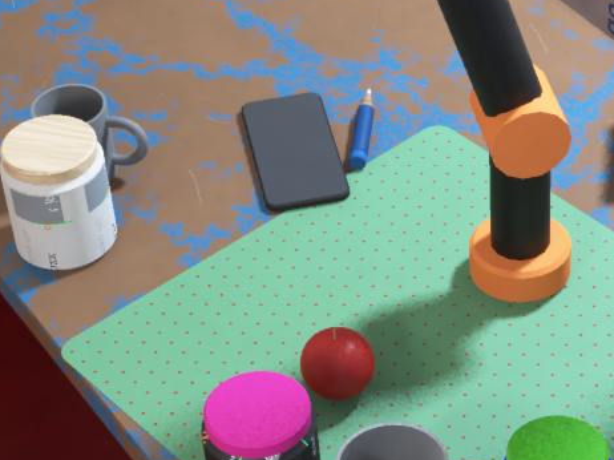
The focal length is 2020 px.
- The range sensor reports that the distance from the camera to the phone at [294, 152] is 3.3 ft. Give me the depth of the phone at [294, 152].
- 3.3 ft.
